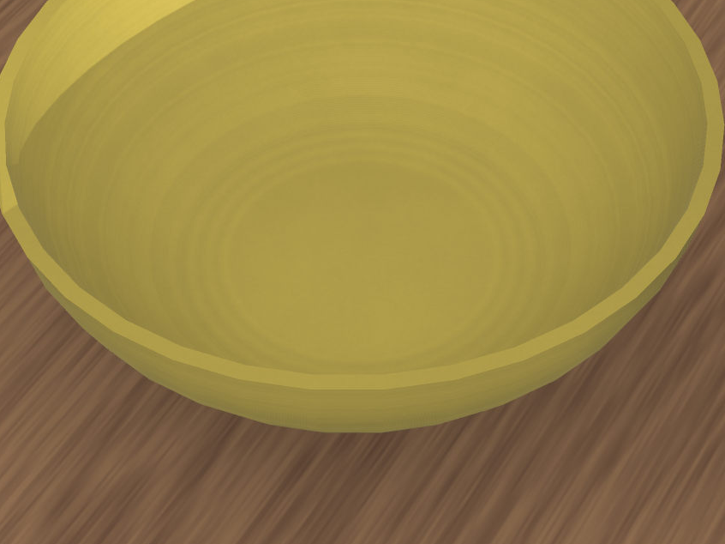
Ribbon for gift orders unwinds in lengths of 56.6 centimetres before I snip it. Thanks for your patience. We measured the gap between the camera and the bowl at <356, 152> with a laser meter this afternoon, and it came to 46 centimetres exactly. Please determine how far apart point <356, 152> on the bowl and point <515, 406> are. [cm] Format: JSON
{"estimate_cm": 8.6}
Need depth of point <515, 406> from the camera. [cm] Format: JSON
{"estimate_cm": 41.2}
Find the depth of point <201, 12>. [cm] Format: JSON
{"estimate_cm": 45.5}
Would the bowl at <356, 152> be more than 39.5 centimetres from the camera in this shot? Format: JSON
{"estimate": true}
